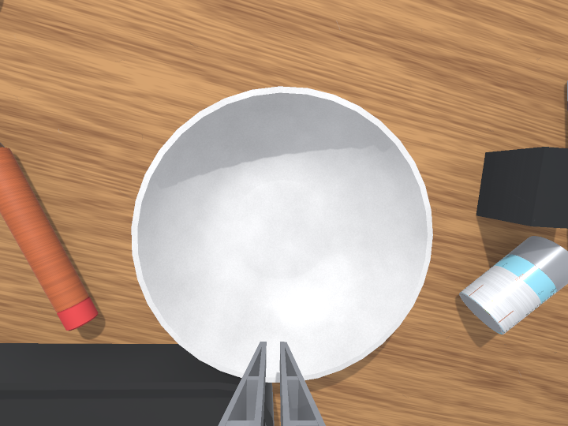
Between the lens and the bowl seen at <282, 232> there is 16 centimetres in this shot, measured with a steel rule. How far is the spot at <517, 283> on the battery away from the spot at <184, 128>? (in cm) 17.5 cm
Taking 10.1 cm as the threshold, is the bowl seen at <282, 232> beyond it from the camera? yes
